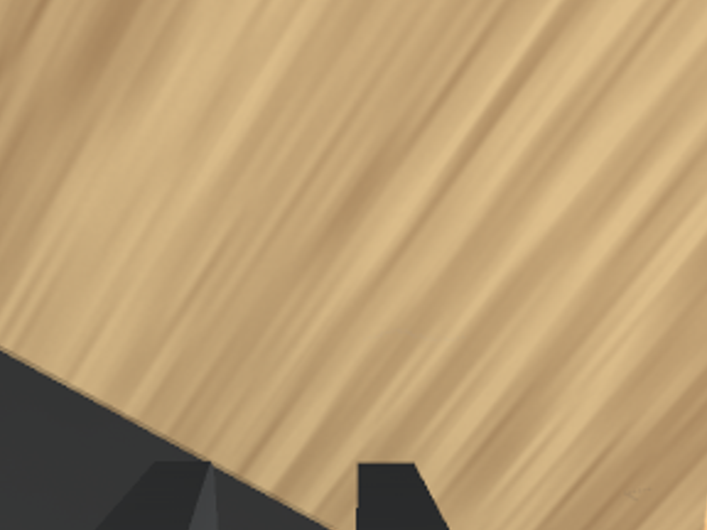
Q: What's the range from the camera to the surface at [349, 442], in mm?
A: Approx. 105 mm.
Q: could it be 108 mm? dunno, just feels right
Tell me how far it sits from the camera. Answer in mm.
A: Approx. 105 mm.
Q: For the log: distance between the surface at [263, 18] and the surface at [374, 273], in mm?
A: Approx. 31 mm.
